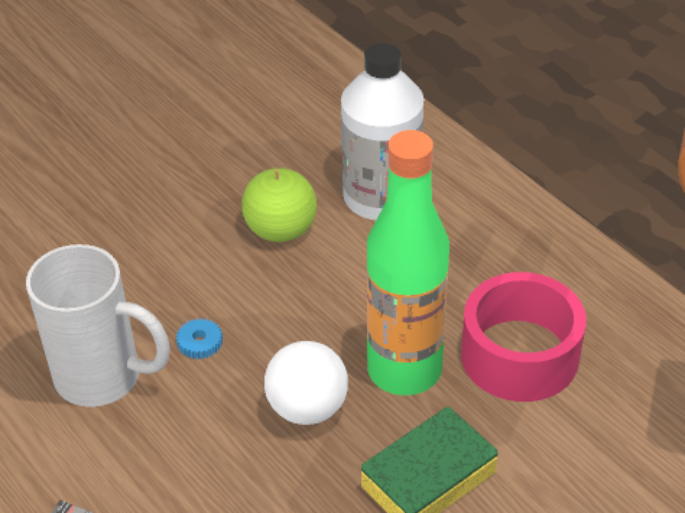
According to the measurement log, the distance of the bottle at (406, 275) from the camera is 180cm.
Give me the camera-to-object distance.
180cm
